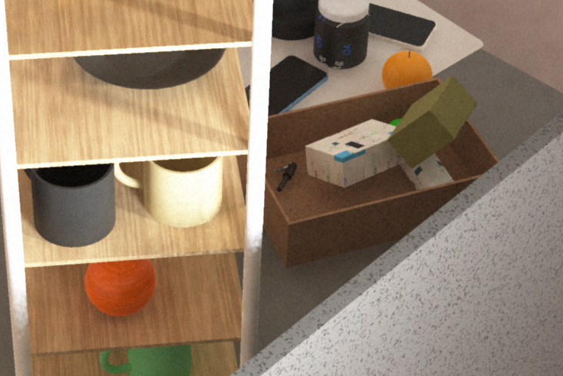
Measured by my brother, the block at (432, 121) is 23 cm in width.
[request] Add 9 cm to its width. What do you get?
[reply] 32 cm
